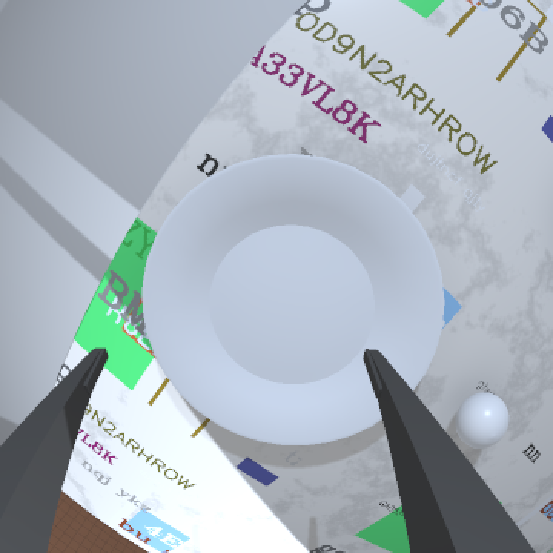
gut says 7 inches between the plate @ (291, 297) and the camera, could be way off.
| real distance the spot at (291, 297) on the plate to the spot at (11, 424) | 69 inches |
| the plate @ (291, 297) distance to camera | 9 inches |
